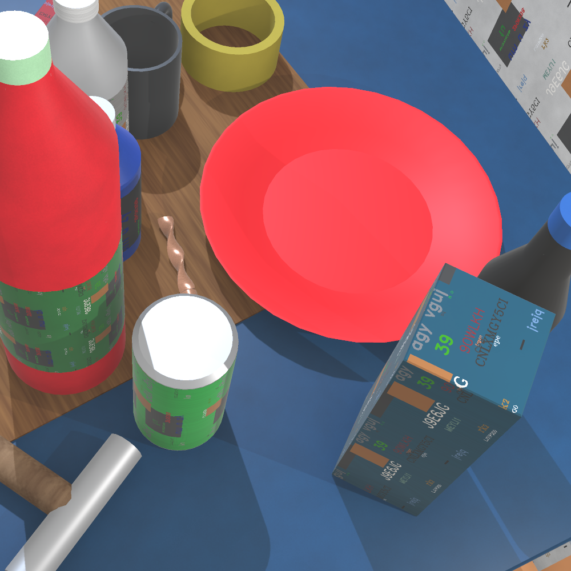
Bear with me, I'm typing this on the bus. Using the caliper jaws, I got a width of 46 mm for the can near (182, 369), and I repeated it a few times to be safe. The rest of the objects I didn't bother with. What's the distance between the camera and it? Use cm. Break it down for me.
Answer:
Real size ≈ 4.6 cm (given)
Edges: (132, 372), (232, 372)
Size in the image = 232 - 132 = 100 px
Focal length ≈ 860 px
Distance = focal length · real size / size in the image = 860 · 4.6 / 100 = 39.6 cm
